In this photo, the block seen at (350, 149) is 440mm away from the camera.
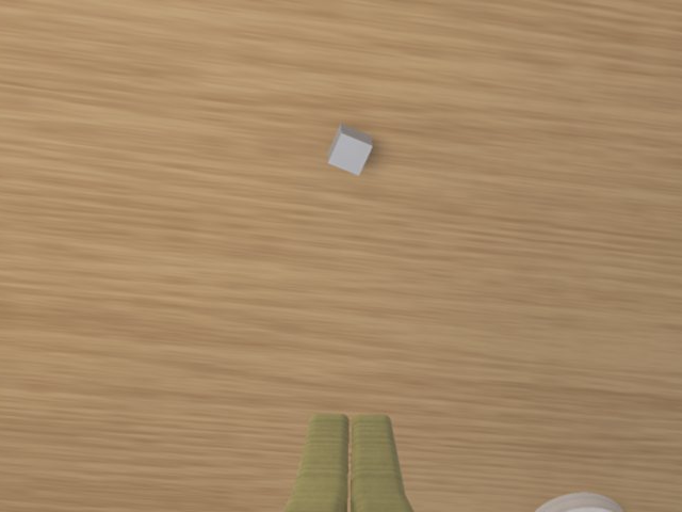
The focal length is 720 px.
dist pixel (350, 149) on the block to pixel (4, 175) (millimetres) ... 224
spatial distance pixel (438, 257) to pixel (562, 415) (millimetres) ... 178
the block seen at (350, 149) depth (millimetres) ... 440
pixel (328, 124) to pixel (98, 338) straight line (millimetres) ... 232
